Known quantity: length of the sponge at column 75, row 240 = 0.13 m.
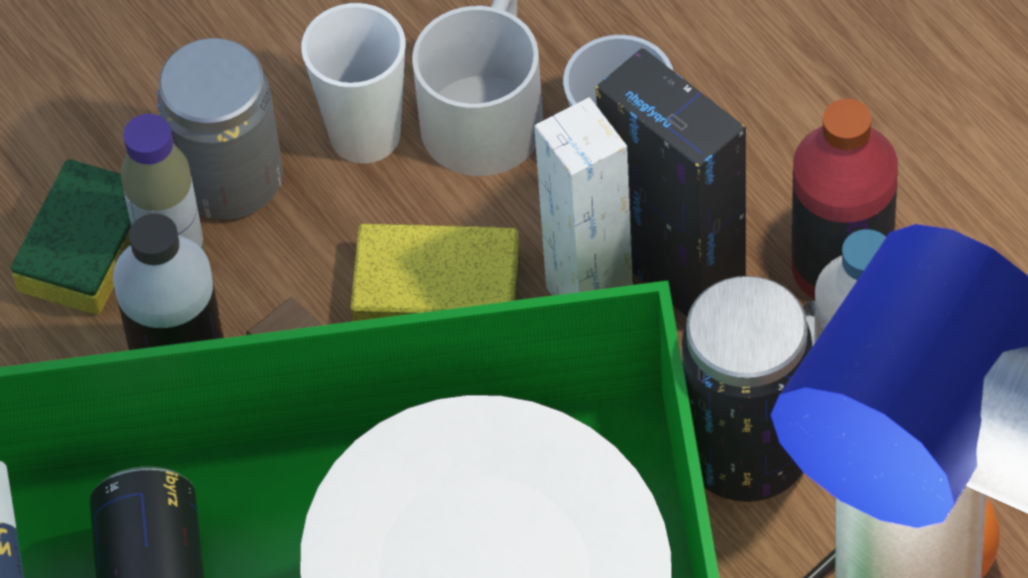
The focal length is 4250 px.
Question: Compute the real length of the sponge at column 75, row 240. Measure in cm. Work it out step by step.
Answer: Physical size = 13.0 cm (from the question)
So the length is 13.0 cm.
